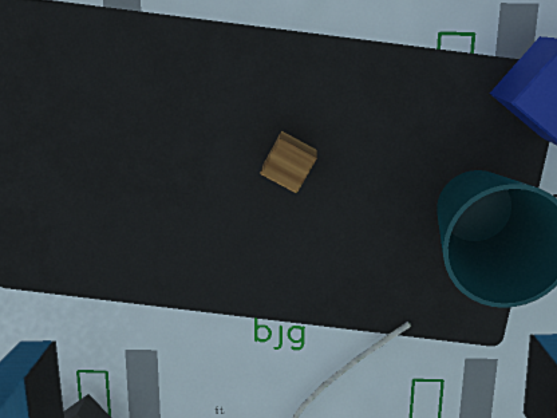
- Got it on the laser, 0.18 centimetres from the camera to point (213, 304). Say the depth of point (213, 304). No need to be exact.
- It looks closer to 49 centimetres, so I'd double-check that 0.18 centimetres.
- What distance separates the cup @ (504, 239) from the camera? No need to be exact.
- It's 44 centimetres away.
